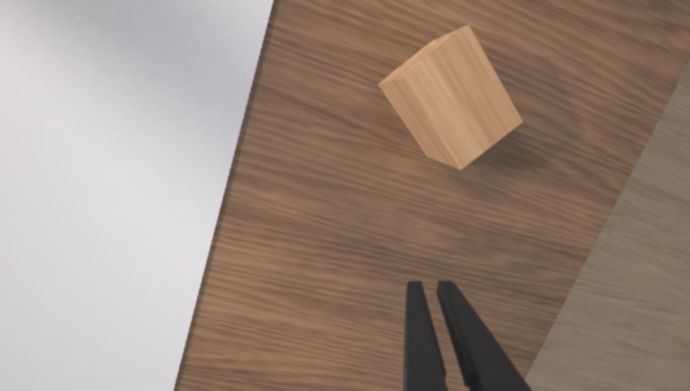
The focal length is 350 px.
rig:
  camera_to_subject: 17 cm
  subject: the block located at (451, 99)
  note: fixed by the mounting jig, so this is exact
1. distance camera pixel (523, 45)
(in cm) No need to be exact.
21 cm.
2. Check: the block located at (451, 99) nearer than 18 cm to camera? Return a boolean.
True
